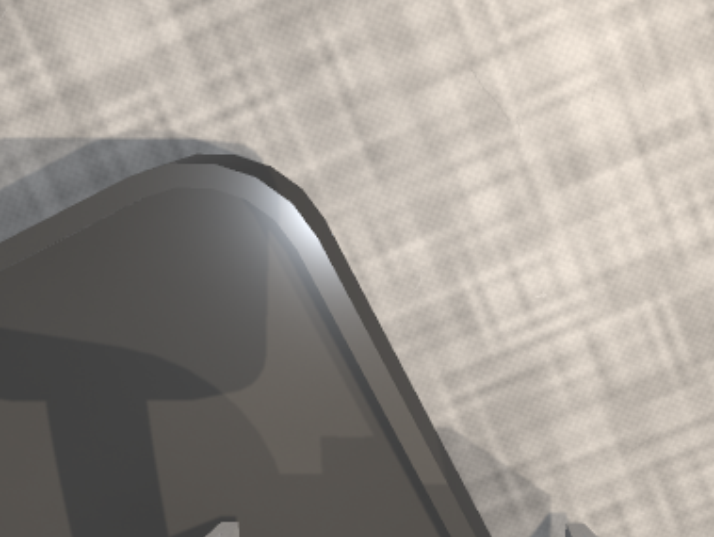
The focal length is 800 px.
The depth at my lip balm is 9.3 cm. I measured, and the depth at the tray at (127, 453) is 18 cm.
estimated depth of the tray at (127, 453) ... 18 cm
